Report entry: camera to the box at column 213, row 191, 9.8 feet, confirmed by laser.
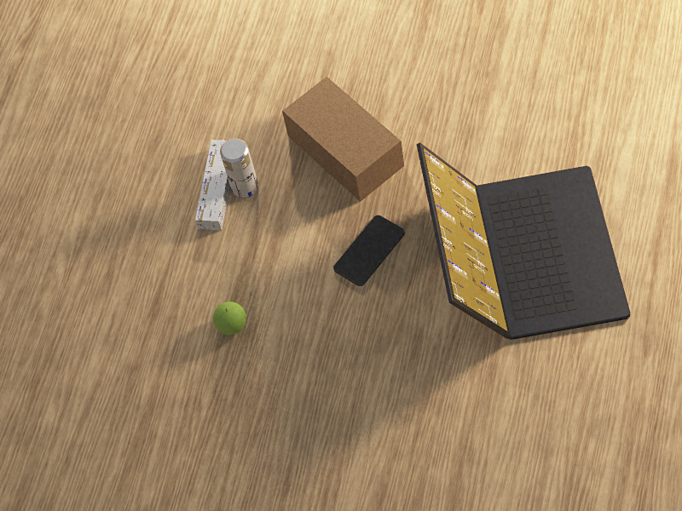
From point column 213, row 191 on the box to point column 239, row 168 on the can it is 0.3 feet.
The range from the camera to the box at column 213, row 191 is 9.8 feet.
